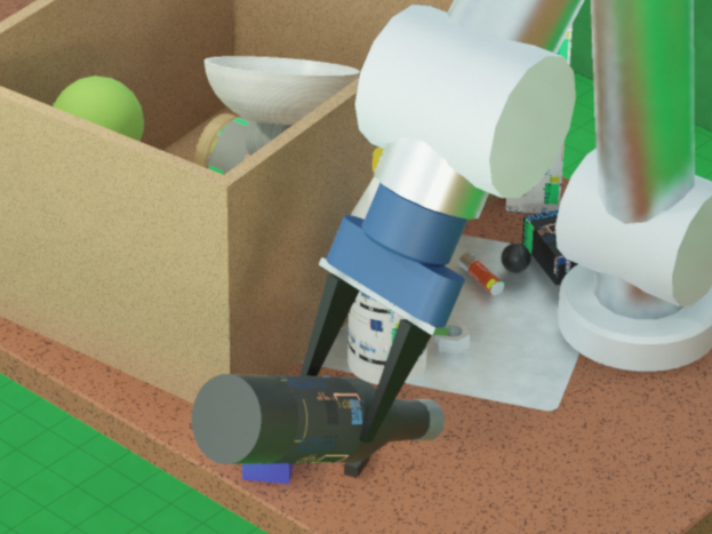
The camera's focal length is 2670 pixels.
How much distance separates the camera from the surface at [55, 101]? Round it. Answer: approx. 2.3 m
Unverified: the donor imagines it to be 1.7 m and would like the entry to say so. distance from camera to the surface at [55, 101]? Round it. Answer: approx. 2.3 m
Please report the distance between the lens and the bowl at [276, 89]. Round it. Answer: approx. 2.2 m
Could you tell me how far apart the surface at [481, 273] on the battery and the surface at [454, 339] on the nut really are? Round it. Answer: approx. 0.1 m
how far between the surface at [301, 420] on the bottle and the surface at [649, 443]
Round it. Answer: approx. 0.4 m
